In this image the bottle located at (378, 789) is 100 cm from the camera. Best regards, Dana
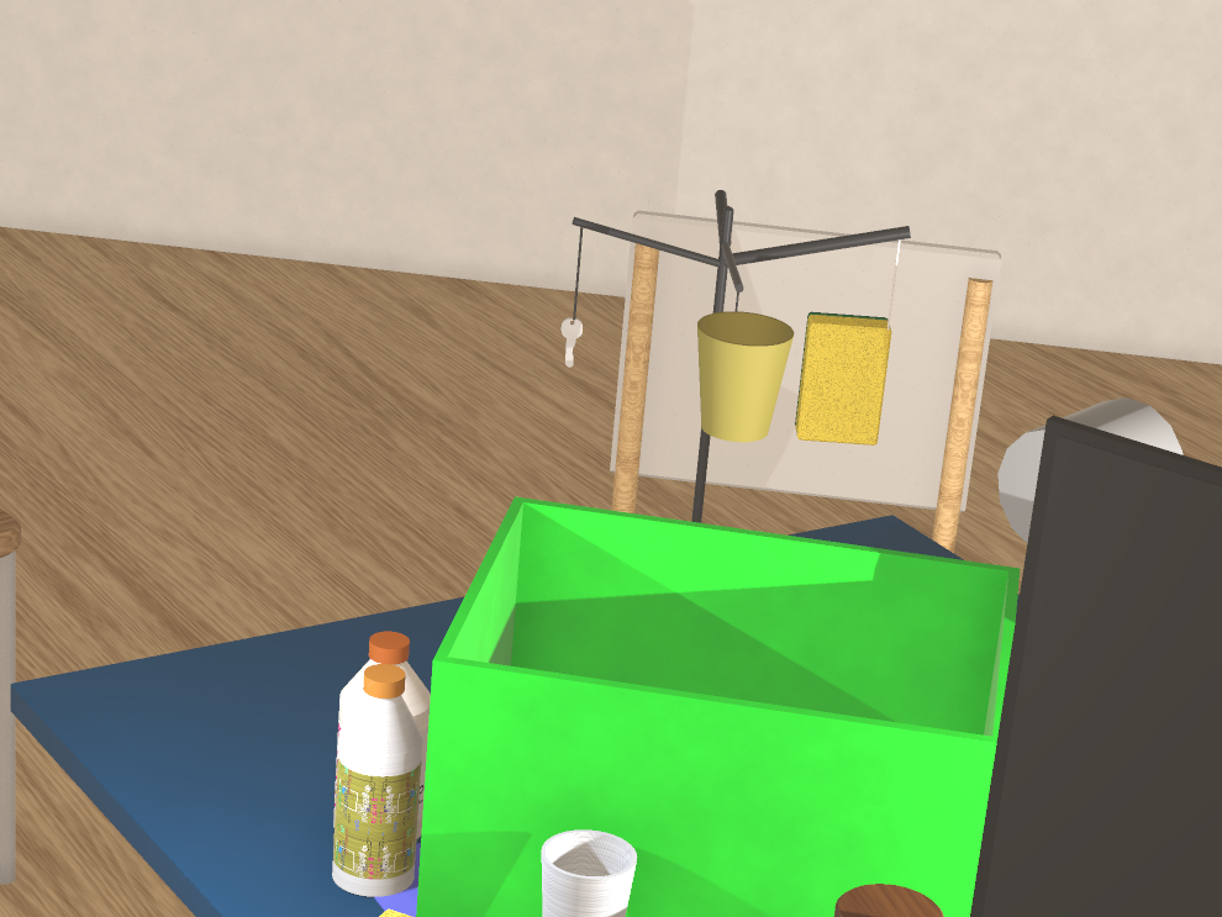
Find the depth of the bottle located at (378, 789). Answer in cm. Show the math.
Depth: about 100.0 cm (from the question)
So the depth is 100.0 cm.
